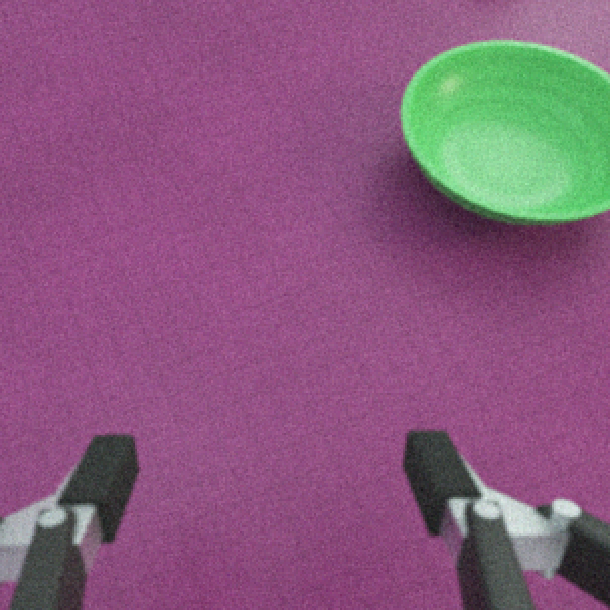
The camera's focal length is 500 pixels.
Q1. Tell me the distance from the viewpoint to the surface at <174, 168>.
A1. 24.3 cm

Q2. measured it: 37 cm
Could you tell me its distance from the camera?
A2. 37 cm

